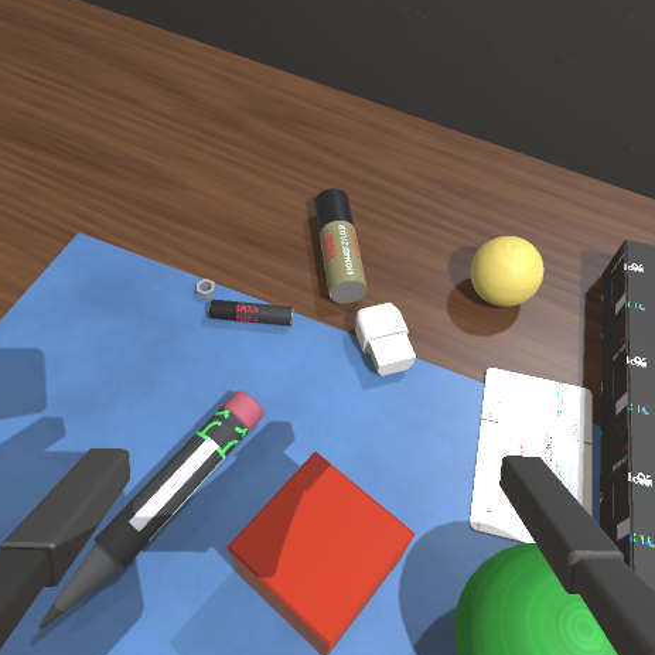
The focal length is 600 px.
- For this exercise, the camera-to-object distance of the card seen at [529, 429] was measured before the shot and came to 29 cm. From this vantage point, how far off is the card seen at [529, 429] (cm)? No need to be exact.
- 29 cm
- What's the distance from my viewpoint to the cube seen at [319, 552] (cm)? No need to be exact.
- 21 cm
